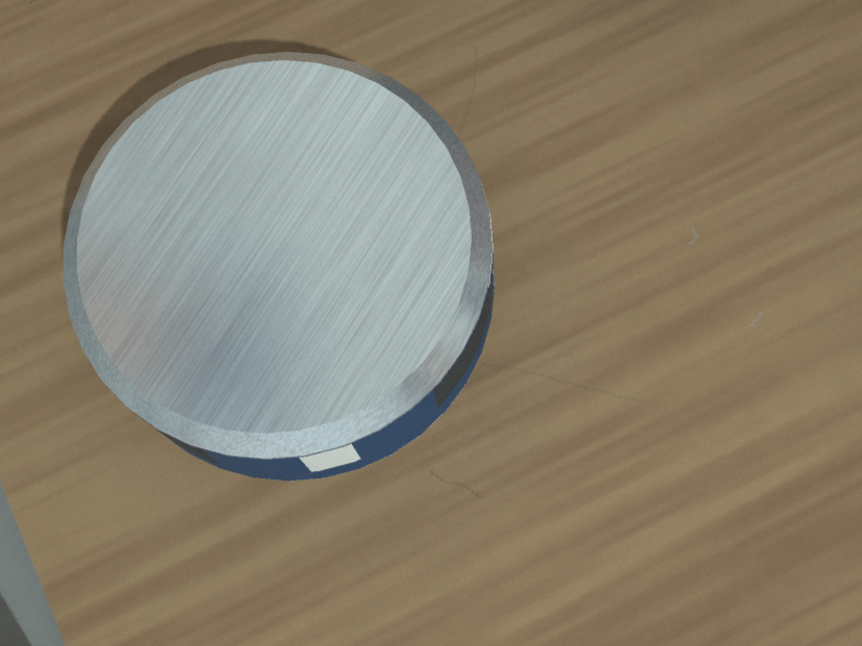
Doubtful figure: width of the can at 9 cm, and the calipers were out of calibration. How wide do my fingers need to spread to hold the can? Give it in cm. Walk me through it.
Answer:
Distance ≈ 26.1 cm
Endpoints: (113, 132), (459, 391)
Size in the image = sqrt((459 - 113)^2 + (391 - 132)^2) = 432 px
Focal length ≈ 1290 px
True size = distance * size in the image / focal length = 26.1 * 432 / 1290 = 8.7 cm
